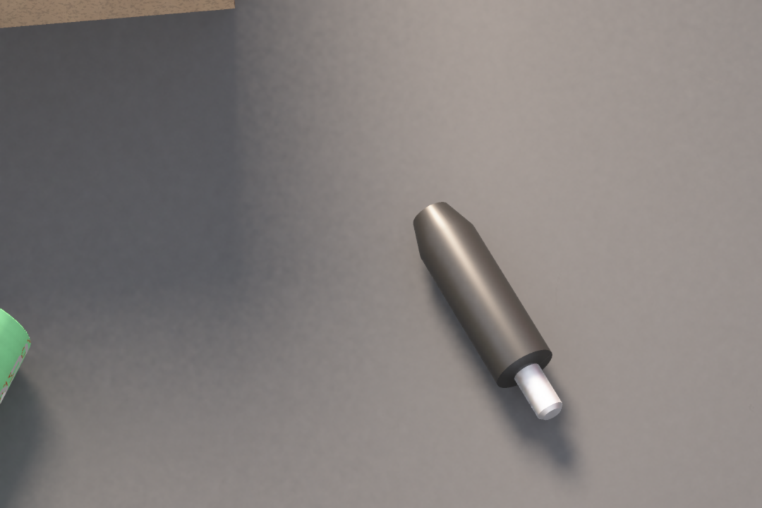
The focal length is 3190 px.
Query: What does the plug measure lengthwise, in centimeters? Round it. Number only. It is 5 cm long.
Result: 5
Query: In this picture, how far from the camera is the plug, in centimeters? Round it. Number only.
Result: 62
